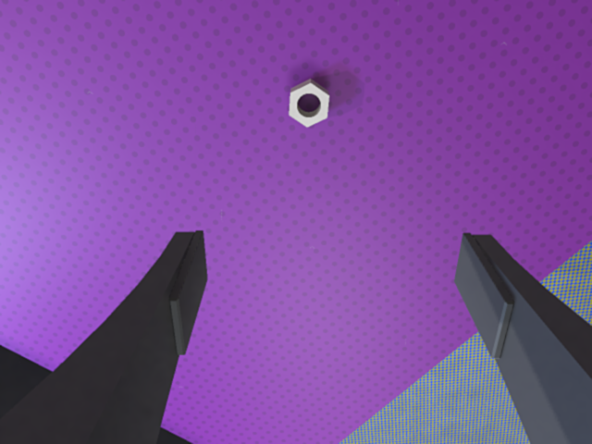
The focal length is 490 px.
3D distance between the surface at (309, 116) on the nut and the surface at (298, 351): 21.9 centimetres
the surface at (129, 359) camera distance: 8.7 centimetres
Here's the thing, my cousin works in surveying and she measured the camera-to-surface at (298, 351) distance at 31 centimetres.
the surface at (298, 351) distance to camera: 31 centimetres
